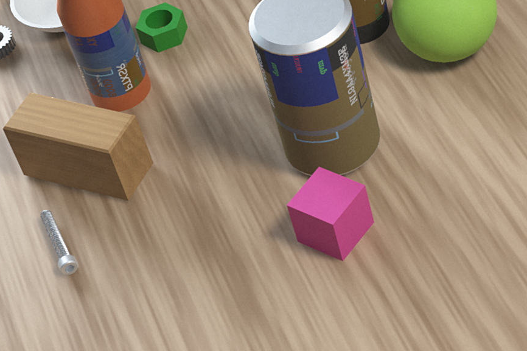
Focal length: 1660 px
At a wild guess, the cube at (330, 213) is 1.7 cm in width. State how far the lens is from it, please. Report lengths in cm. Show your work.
Real size ~ 5.0 cm
Edges: (300, 189), (361, 237)
Size in pixels = sqrt((361 - 300)**2 + (237 - 189)**2) = 78 px
Distance = focal length * real size / size in pixels = 1660 * 5.0 / 78 = 106.4 cm
